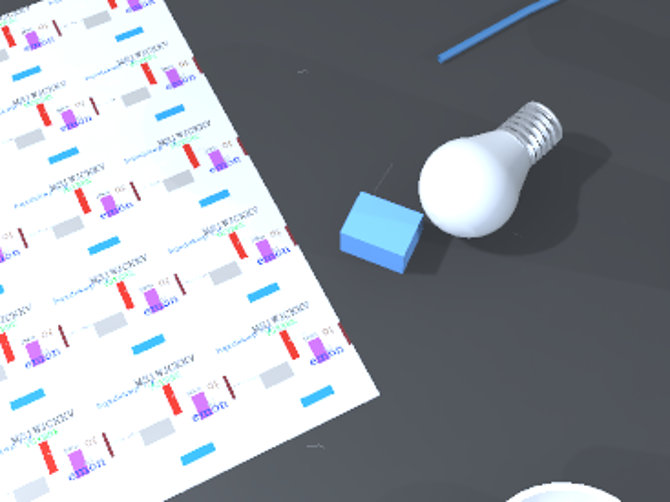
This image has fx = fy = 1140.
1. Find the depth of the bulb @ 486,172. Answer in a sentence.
The bulb @ 486,172 sits 21 inches from the camera.
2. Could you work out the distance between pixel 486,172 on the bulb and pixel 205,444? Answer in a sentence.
A straight line from pixel 486,172 on the bulb to pixel 205,444 would be 7.1 inches long.
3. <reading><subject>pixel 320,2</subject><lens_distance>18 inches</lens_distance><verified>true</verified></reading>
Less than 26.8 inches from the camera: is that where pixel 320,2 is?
Yep
